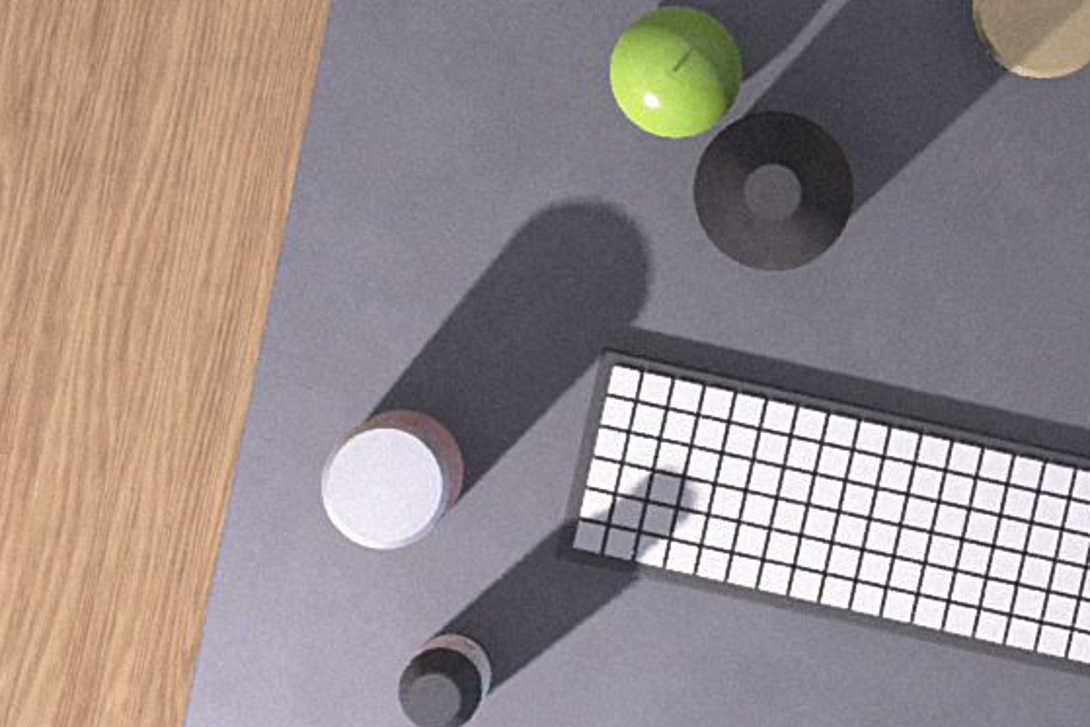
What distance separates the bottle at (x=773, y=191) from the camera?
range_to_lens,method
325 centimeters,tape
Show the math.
Distance = 325.0 cm (your figure)
There's nothing to calculate: the depth is 325.0 cm.
